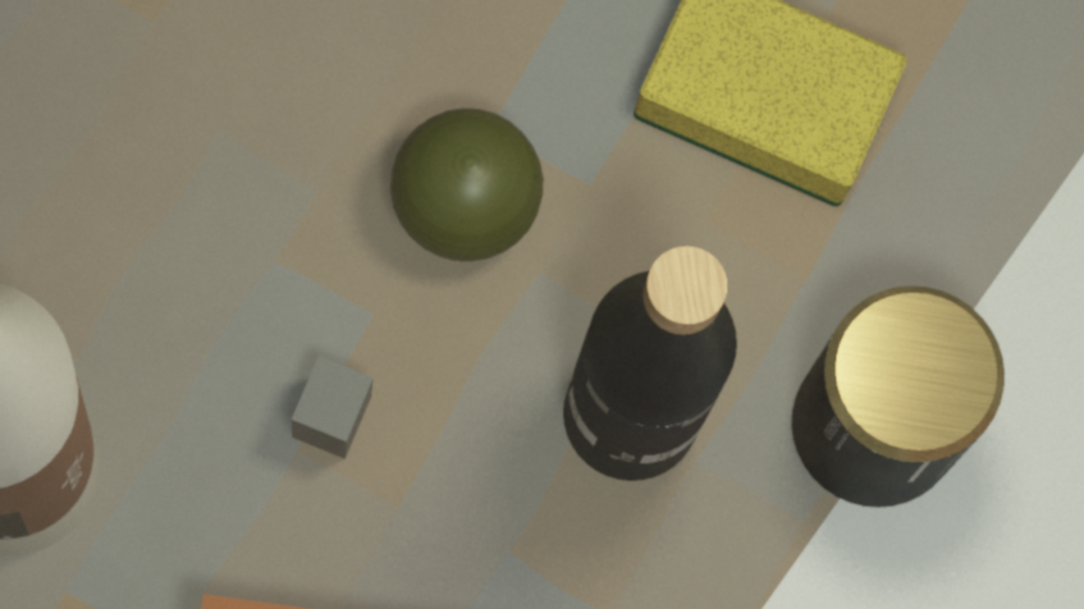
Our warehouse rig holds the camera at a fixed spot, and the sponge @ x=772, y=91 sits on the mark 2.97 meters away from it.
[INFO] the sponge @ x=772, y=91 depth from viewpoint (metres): 2.97
